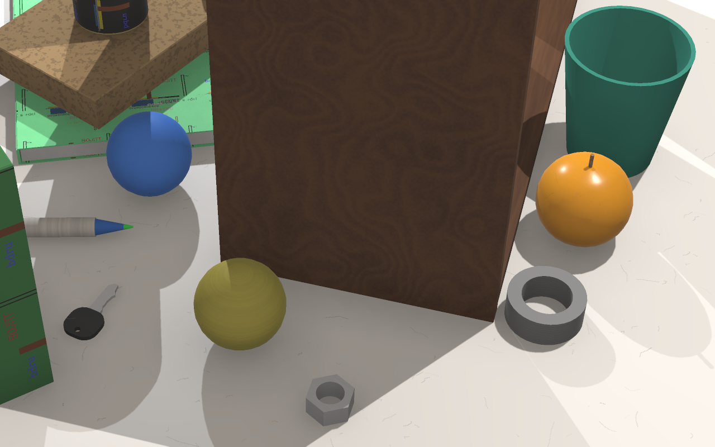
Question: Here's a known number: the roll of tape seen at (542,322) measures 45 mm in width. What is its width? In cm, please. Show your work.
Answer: True size = 4.5 cm (given)
So the width is 4.5 cm.
